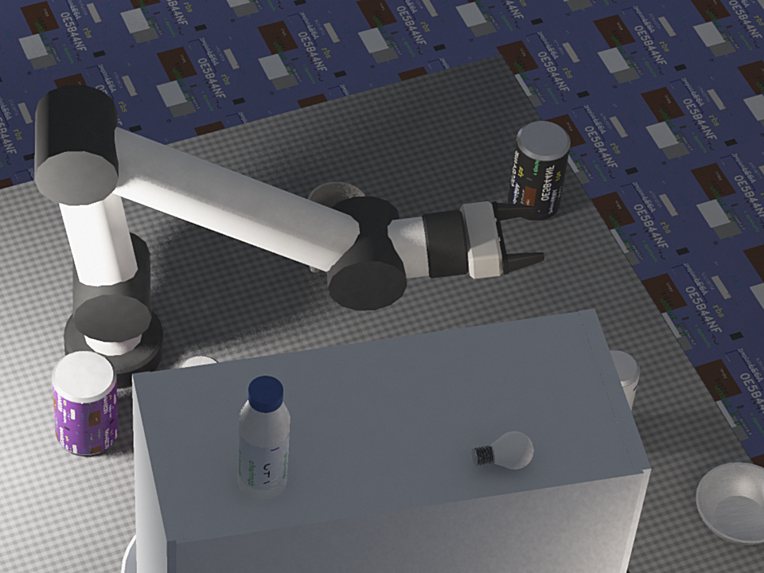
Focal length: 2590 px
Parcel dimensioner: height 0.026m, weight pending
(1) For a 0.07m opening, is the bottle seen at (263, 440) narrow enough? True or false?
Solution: True
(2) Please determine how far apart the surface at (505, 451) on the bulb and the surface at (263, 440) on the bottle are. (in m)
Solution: Around 0.23m
